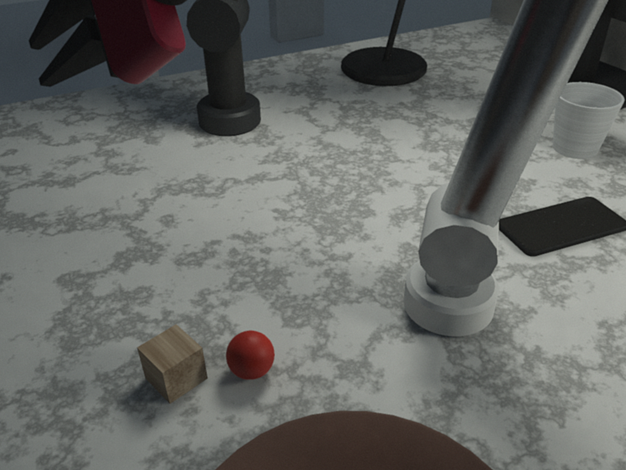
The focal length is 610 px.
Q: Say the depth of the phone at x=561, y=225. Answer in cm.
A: 69.3 cm
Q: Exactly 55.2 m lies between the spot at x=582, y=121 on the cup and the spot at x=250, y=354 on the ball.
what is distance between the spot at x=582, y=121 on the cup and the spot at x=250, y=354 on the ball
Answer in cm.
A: That 55.2 m doesn't fit this picture. I'd estimate 55.2 cm.
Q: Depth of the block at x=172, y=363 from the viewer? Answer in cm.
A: 49.6 cm
